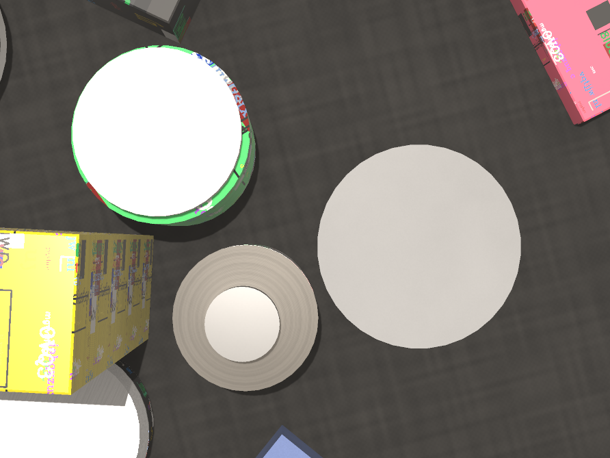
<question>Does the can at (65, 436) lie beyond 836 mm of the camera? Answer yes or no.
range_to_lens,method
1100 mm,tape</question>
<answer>Yes</answer>
